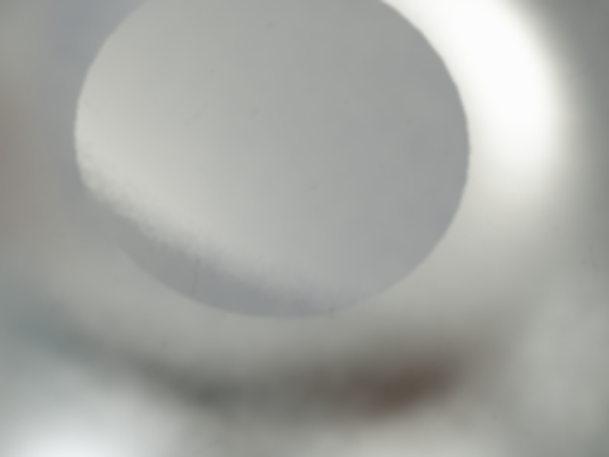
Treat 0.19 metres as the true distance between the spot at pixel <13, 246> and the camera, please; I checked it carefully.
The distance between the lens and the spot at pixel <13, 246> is 0.19 metres.
